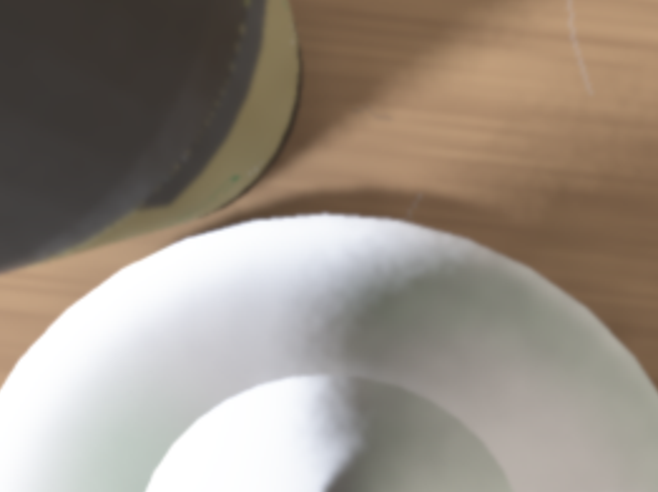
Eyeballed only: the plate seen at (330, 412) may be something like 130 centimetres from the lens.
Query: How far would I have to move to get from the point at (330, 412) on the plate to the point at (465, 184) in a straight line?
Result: 5.3 centimetres.
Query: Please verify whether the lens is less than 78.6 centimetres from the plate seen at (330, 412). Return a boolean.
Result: True
